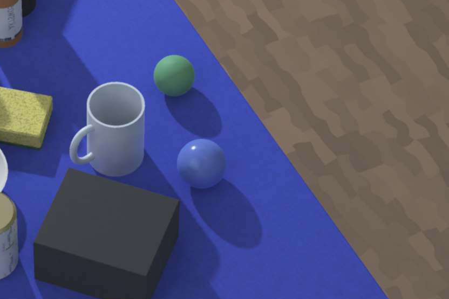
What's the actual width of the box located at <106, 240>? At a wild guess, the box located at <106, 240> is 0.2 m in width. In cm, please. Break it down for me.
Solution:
Distance from the camera: about 375.6 cm
Opposite edges: (44, 220), (168, 258)
Apparent size = sqrt((168 - 44)^2 + (258 - 220)^2) = 130 px
Focal length: about 2880 px
True size = distance from the camera * apparent size / focal length = 375.6 * 130 / 2880 = 17.0 cm
